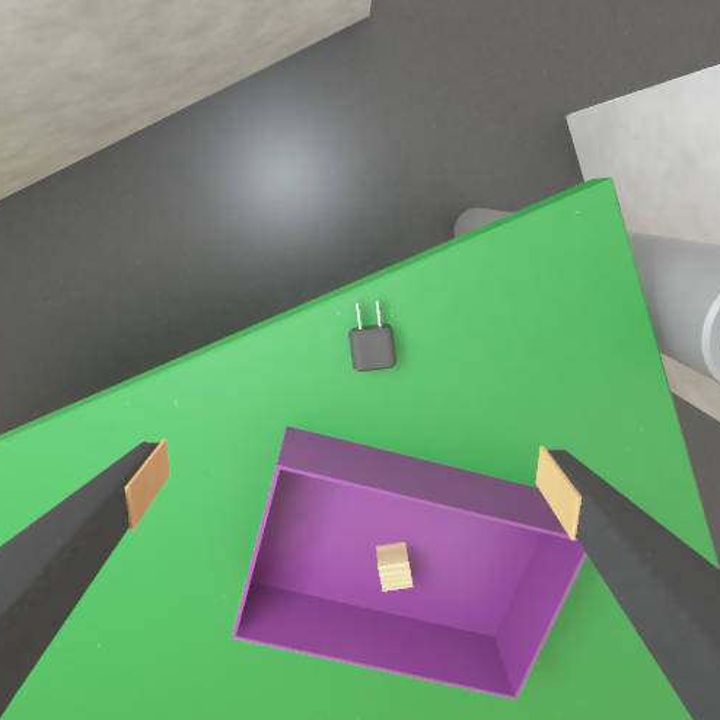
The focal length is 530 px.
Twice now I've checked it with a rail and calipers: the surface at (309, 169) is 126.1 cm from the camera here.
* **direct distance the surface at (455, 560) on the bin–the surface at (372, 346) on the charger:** 22.3 cm
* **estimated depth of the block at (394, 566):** 45.5 cm
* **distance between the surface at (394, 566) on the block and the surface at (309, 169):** 103.7 cm
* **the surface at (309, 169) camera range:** 126.1 cm
